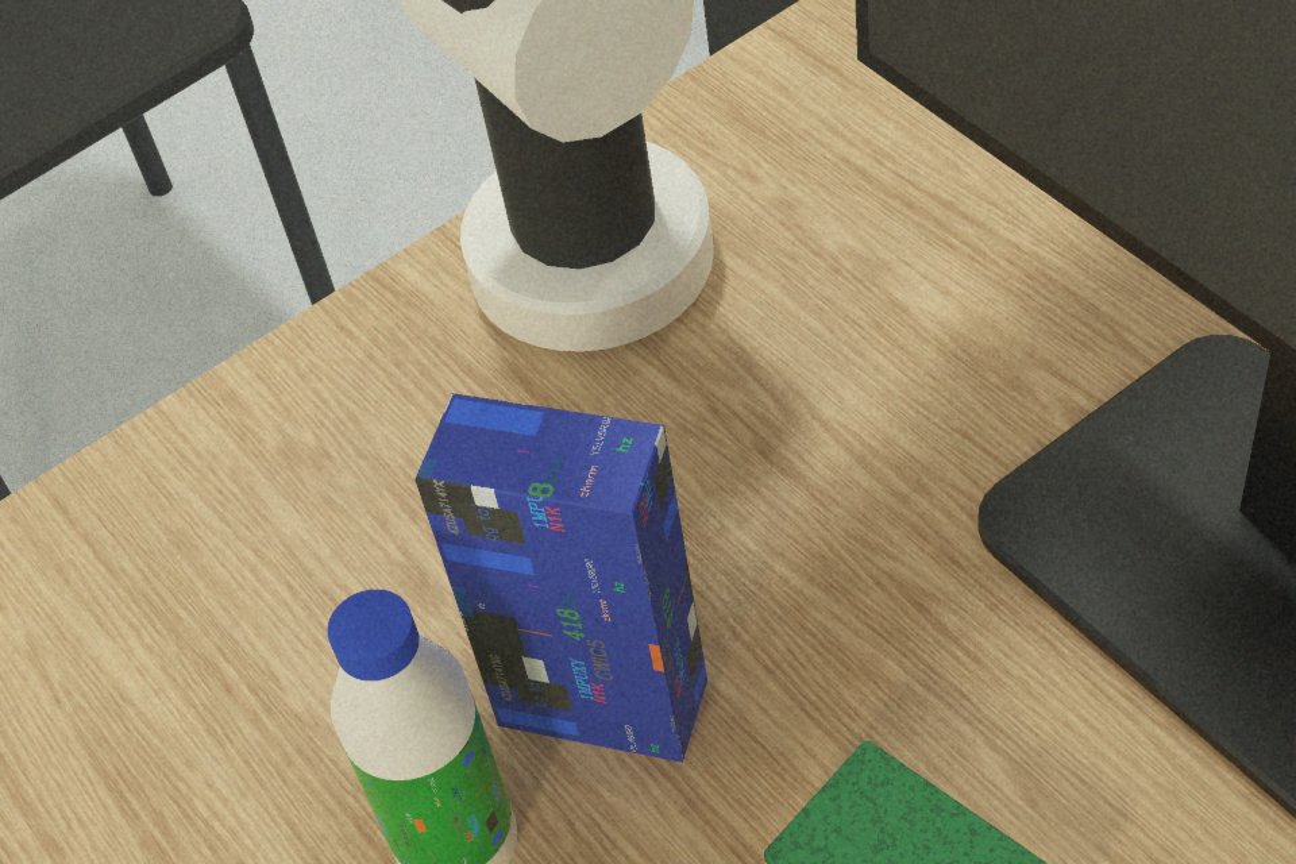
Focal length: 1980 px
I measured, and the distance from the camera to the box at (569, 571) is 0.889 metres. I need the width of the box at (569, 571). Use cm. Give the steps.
Distance = 88.9 cm, as given
Edge pixels: (455, 596), (685, 557)
Size in the image = sqrt((685 - 455)^2 + (596 - 557)^2) = 233 px
Physical size = distance * size in the image / focal length = 88.9 * 233 / 1980 = 10.5 cm
